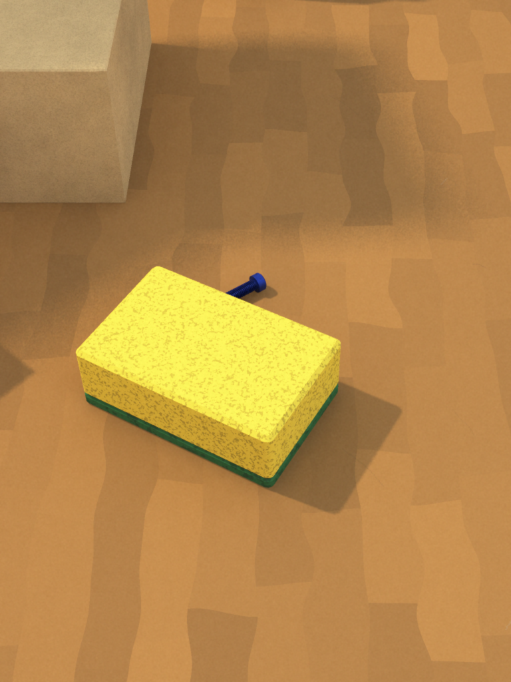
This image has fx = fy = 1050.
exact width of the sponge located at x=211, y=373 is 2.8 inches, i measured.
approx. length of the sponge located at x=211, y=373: 4.1 inches.
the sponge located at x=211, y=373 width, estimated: 2.8 inches.
